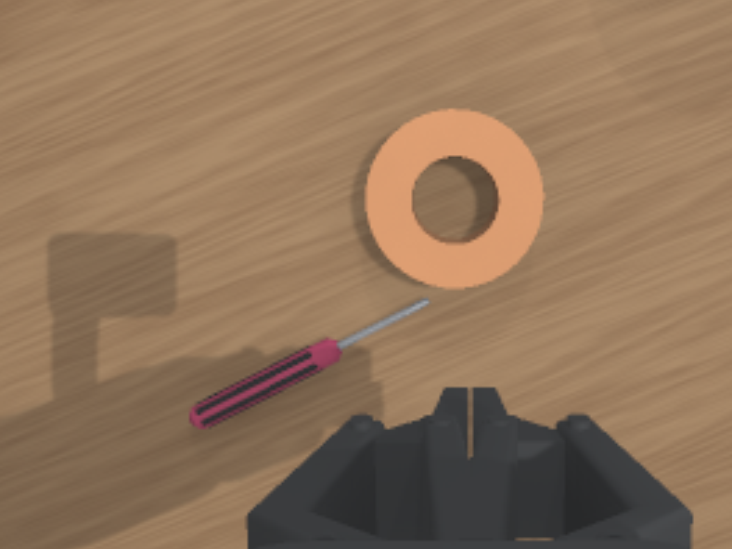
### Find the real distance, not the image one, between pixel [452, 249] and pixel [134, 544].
0.183 m

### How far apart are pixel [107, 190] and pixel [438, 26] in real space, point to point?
0.14 m

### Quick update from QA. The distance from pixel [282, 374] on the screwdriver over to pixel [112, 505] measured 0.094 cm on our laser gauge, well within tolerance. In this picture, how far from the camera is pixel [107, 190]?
0.274 m

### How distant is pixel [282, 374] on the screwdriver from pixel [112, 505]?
Roughly 0.094 m. The 0.094 cm figure must have the wrong number or unit.

